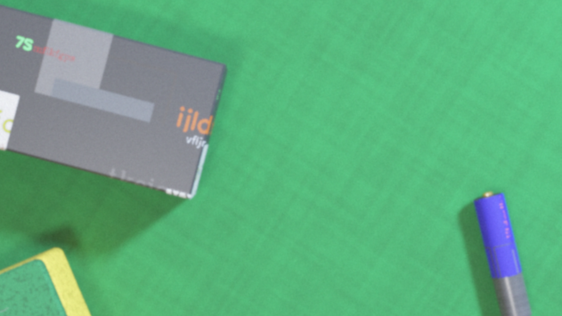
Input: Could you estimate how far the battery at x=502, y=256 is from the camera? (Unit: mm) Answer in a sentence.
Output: That's 368 millimetres.
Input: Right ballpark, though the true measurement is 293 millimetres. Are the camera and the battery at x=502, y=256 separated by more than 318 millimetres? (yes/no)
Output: no
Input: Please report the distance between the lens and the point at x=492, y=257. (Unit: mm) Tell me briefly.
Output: 294 millimetres from the camera.
